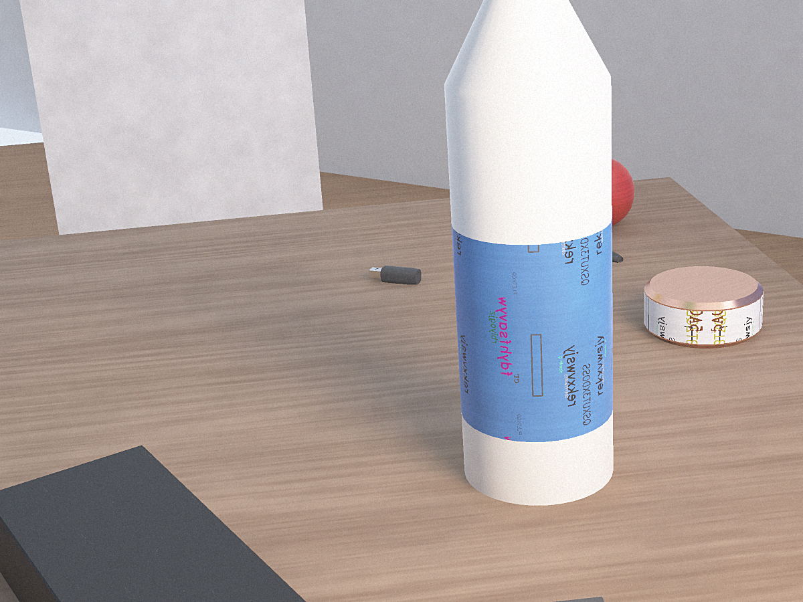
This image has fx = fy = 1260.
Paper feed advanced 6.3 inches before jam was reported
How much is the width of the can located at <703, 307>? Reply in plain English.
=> About 3.3 inches across.
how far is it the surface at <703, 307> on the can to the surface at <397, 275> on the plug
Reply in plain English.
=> 11 inches
